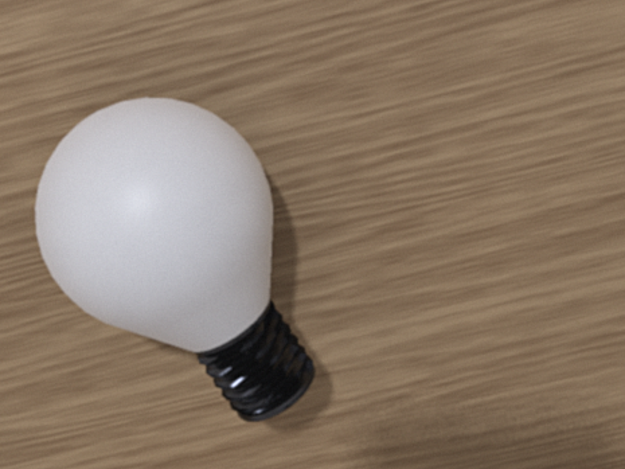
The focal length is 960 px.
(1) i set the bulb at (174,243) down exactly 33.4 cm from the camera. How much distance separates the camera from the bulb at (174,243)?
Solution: 33.4 cm
